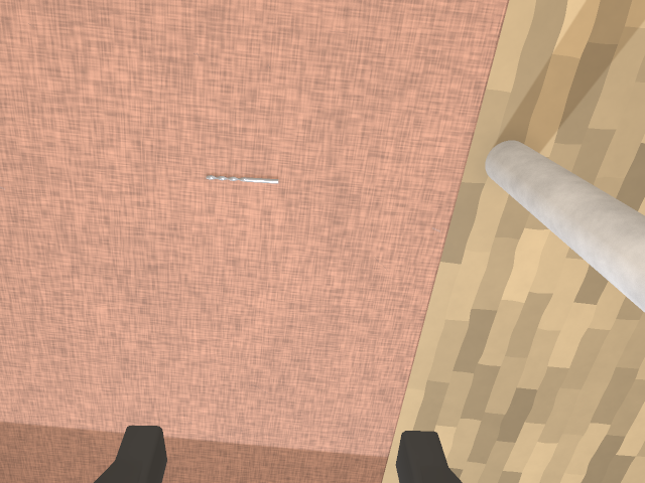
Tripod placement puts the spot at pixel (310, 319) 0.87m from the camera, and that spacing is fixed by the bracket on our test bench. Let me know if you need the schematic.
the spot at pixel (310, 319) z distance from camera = 0.87m.
